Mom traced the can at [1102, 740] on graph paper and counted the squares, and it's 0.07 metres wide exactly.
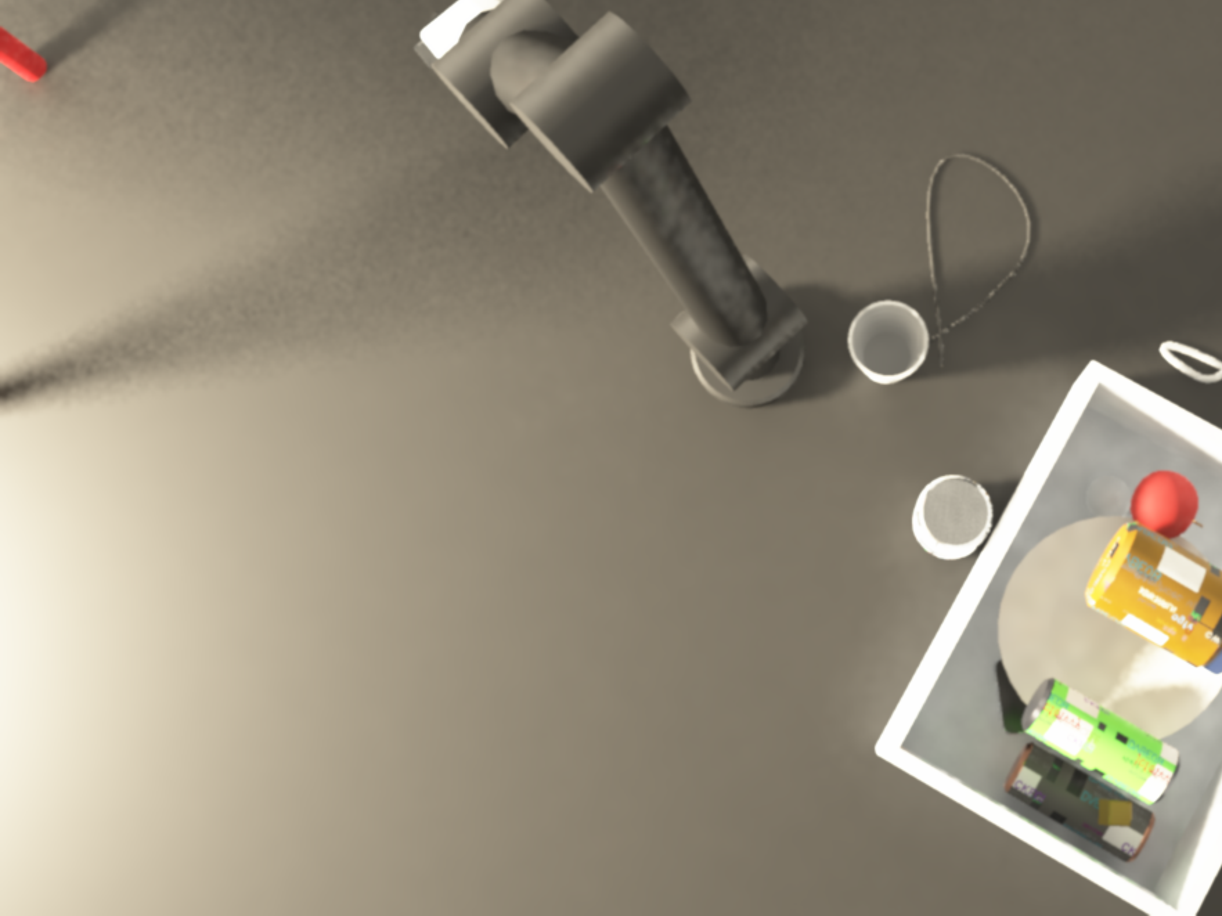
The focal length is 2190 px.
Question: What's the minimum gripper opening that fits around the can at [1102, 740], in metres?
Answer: 0.07

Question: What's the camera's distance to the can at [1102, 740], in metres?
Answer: 2.58

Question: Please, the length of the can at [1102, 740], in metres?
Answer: 0.19

